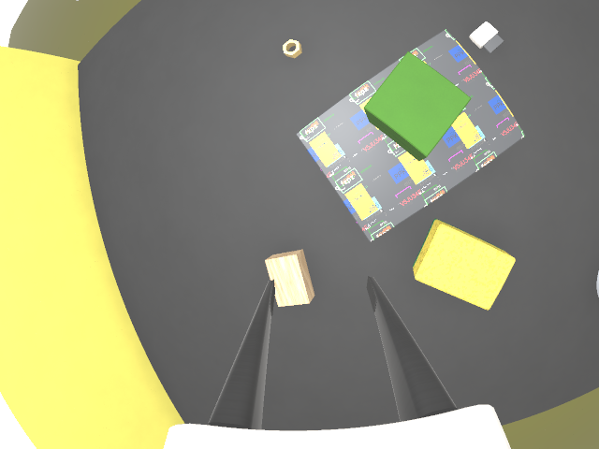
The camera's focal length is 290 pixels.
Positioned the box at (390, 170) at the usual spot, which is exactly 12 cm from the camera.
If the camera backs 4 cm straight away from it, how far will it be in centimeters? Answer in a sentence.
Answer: That comes to 16 cm.
